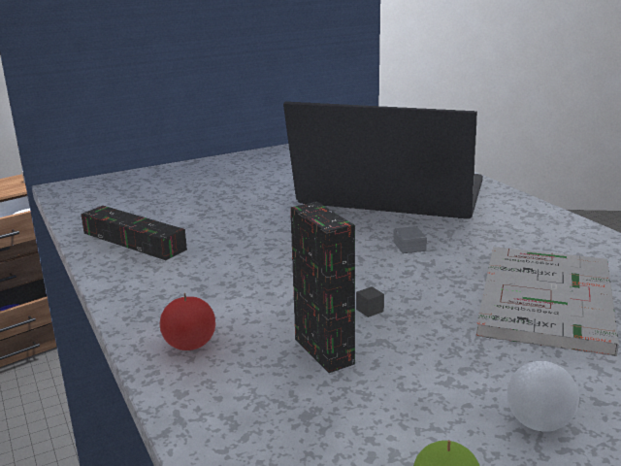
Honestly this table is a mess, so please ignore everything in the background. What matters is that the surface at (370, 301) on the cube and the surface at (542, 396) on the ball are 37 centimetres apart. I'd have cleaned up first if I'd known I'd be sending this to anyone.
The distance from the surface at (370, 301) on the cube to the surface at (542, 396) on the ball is 37 centimetres.
